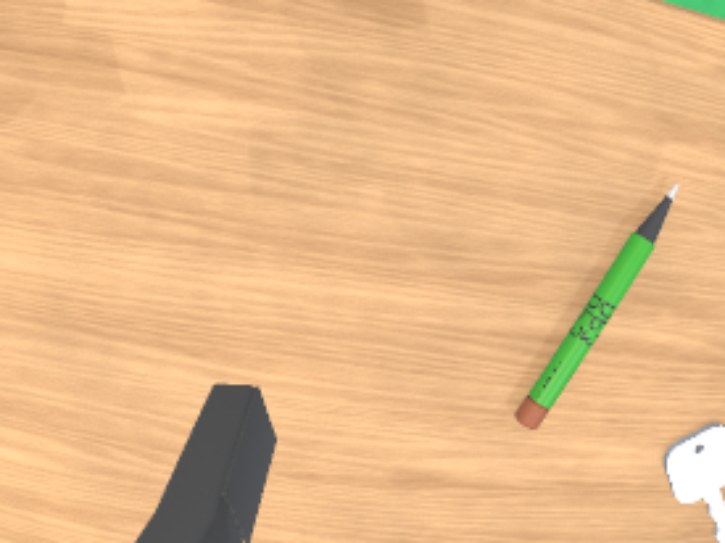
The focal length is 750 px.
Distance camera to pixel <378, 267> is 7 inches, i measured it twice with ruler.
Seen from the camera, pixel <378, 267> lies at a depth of 7 inches.
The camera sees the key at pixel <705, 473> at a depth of 8 inches.
